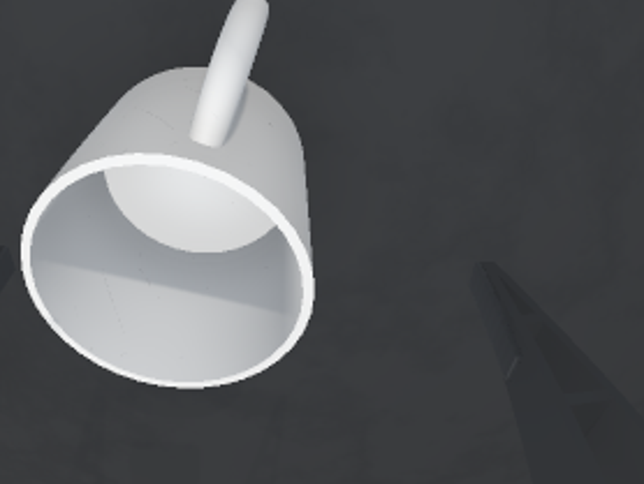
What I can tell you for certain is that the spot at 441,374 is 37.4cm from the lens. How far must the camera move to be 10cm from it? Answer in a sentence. That comes to 27.4cm.
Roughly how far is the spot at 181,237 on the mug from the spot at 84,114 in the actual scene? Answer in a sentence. It comes to 9cm.
